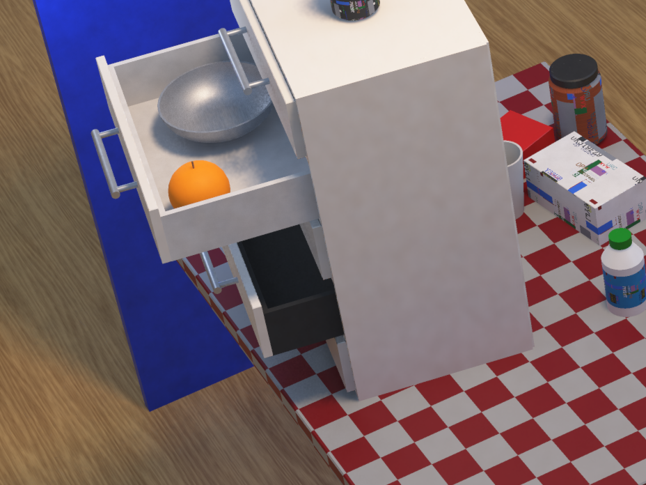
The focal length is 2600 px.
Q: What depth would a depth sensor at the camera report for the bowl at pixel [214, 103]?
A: 3.5 meters
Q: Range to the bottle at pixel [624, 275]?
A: 3.4 meters
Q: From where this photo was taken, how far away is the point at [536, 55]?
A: 5.1 meters
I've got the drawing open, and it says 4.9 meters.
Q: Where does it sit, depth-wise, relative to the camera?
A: 4.9 meters
